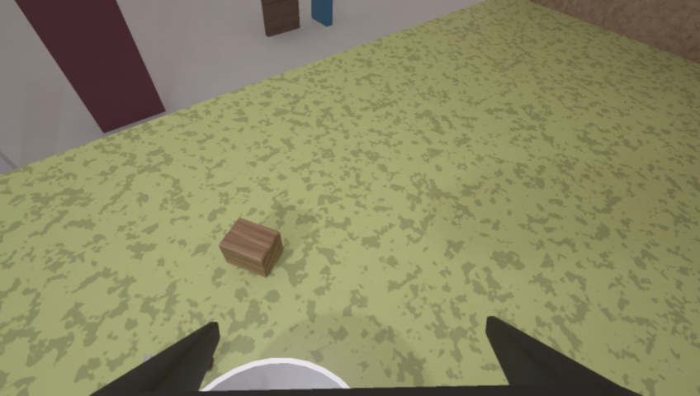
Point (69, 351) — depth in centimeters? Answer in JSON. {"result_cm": 22.9}
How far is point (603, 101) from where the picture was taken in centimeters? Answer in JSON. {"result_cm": 48.8}
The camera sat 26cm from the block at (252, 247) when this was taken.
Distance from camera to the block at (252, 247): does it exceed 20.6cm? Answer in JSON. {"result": true}
